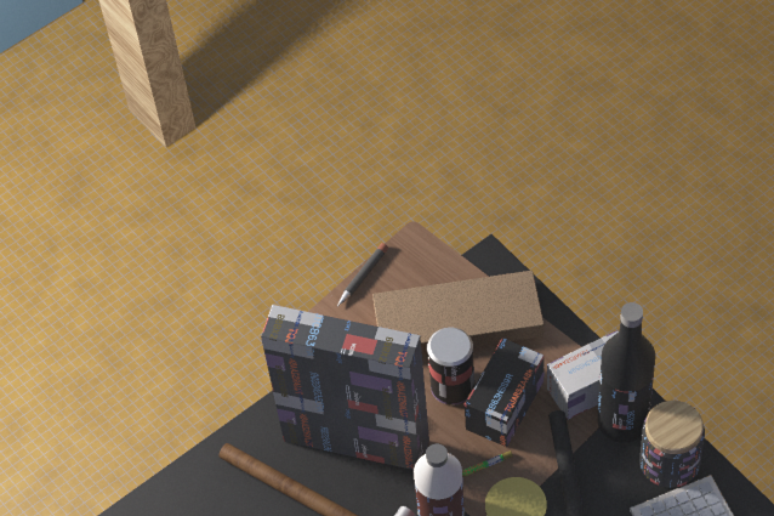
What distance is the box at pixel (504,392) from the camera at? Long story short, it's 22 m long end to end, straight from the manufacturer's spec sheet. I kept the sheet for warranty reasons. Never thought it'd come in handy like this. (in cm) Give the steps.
22 m can't be right, so I'll go by the picture.
True size ≈ 14.4 cm
Edges: (480, 434), (528, 349)
Apparent size = √((528 − 480)² + (434 − 349)²) = 98 px
Focal length ≈ 2000 px
Depth = focal length × true size / apparent size = 2000 × 14.4 / 98 = 293.9 cm
